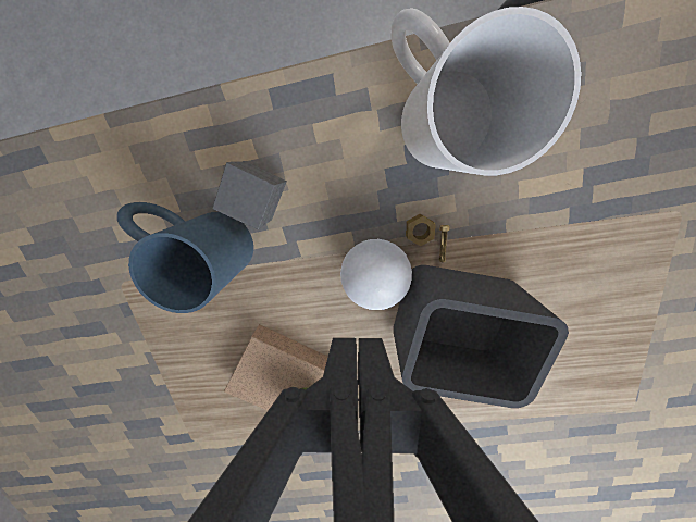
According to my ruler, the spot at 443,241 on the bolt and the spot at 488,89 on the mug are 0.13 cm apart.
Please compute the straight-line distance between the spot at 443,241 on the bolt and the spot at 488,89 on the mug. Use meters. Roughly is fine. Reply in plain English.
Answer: I think there's been a mix-up: it looks like 0.13m, not 0.13 cm.
